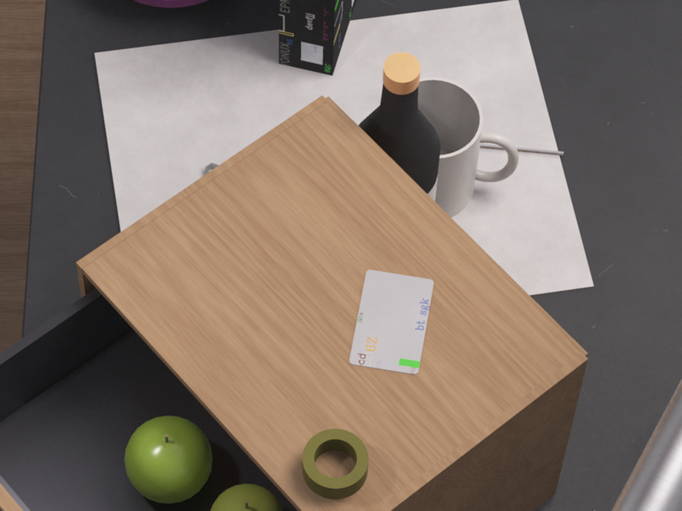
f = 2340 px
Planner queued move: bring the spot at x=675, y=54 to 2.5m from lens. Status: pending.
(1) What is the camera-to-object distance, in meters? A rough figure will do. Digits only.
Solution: 2.3
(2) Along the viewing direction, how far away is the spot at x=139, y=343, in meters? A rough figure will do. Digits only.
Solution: 1.9
